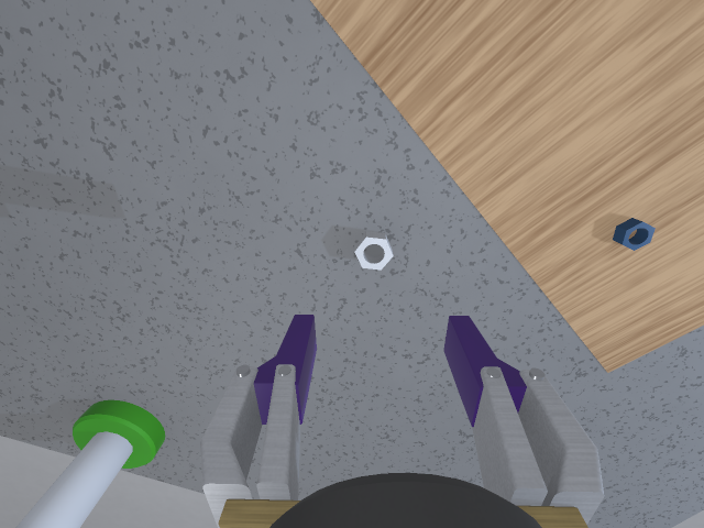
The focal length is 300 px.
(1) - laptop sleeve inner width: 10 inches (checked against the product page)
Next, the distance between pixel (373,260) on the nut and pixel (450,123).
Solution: 4 inches
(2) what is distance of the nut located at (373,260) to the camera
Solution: 9 inches
